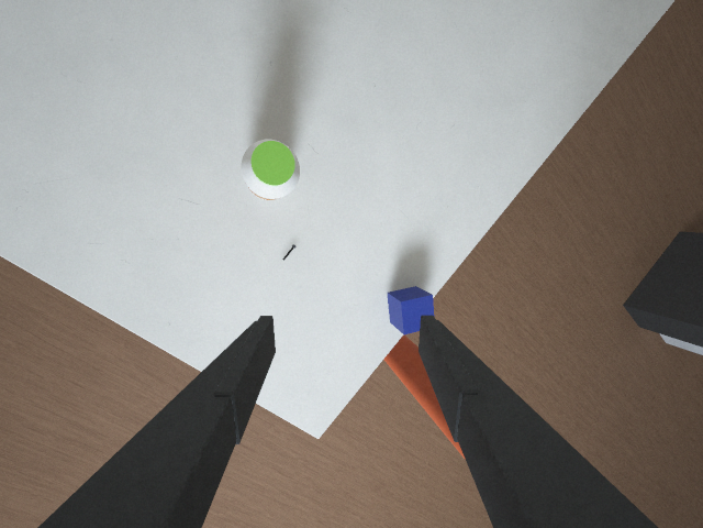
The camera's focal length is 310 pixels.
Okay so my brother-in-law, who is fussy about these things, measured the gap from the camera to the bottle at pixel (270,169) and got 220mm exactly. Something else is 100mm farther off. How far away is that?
320mm
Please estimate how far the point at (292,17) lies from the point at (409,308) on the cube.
339mm
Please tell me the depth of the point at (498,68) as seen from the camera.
396mm
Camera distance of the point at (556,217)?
1604mm
